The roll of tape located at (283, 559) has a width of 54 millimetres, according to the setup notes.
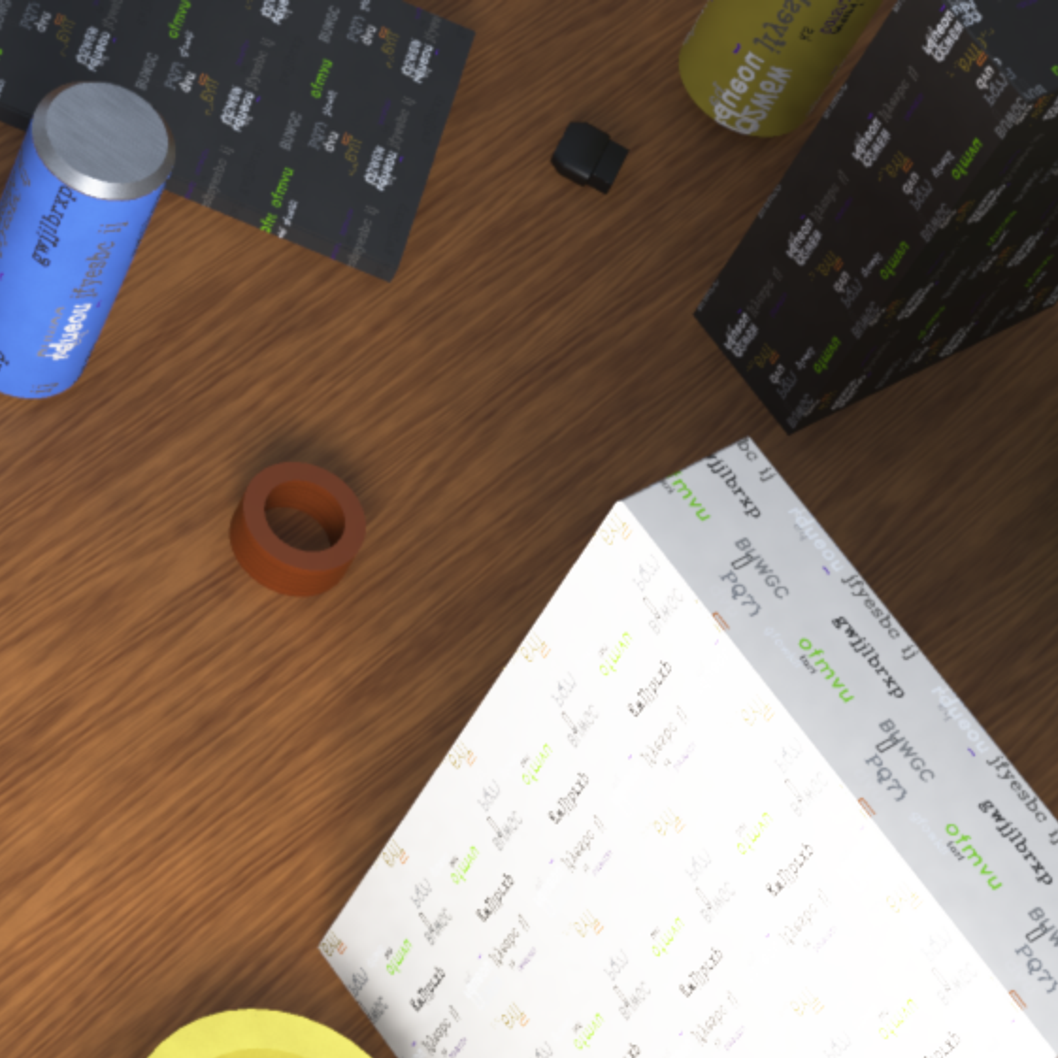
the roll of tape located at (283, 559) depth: 1659 millimetres.
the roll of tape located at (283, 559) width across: 54 millimetres.
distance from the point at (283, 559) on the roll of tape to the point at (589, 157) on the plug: 303 millimetres.
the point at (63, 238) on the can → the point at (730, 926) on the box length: 427 millimetres.
